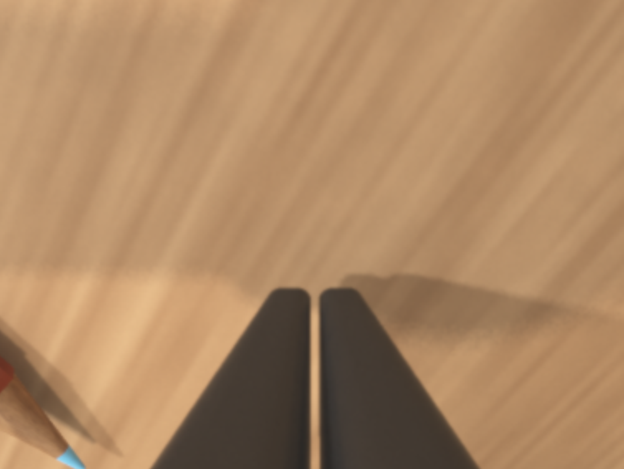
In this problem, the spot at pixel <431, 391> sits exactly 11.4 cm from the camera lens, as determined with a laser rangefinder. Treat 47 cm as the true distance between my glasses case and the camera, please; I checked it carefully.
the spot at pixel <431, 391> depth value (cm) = 11.4
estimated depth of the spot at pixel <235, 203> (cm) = 9.8
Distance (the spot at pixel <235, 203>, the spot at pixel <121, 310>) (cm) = 2.8
